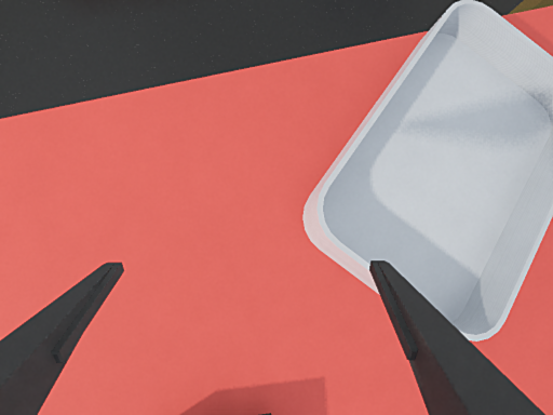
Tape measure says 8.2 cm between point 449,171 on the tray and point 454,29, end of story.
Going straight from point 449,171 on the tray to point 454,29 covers 8.2 cm.
